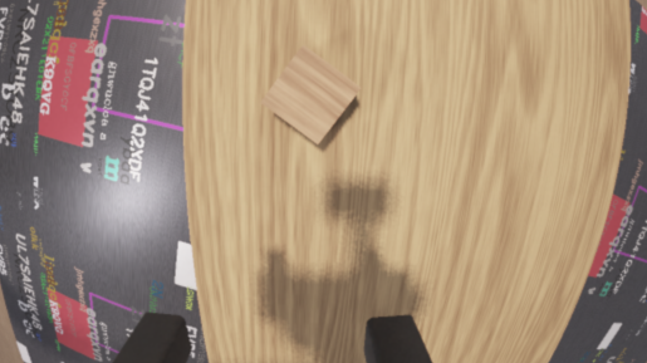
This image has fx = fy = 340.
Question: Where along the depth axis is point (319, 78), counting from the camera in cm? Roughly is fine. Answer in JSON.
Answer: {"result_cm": 18}

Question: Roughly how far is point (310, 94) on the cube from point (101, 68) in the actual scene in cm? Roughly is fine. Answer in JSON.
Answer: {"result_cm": 17}

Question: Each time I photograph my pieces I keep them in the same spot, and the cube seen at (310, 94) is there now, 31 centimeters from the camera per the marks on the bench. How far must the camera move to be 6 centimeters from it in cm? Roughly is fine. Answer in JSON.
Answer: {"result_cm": 25}

